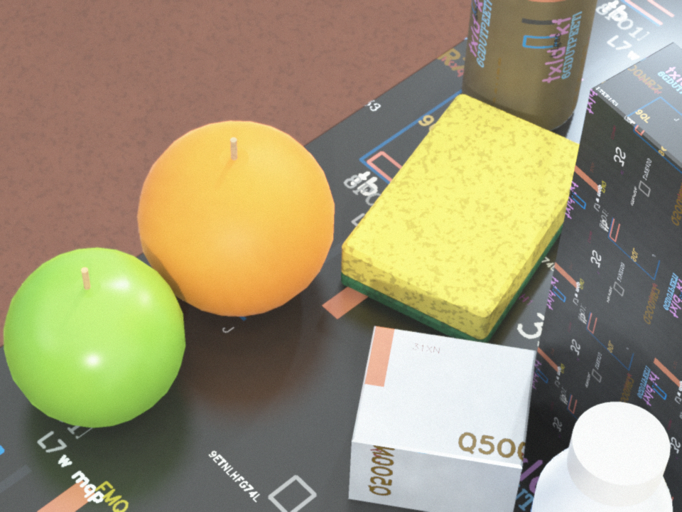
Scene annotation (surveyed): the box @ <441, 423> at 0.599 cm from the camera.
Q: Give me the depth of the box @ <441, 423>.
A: It looks closer to 0.599 m, so I'd double-check that 0.599 cm.
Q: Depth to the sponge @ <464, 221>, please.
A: 0.681 m from the camera.
